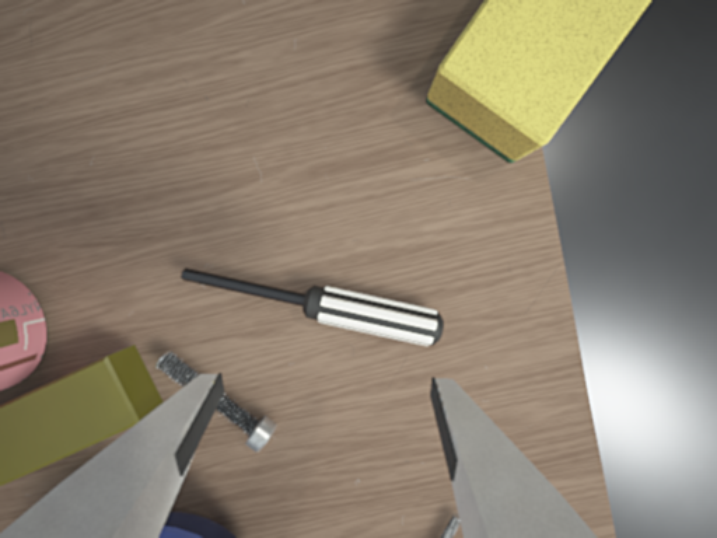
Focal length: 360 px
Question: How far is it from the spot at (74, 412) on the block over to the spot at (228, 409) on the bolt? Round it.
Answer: approx. 8 centimetres

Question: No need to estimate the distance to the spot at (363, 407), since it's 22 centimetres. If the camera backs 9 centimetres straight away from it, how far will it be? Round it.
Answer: 31 centimetres

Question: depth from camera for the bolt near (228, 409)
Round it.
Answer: approx. 21 centimetres

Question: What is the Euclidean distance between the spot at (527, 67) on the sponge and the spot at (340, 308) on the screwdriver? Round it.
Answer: approx. 15 centimetres

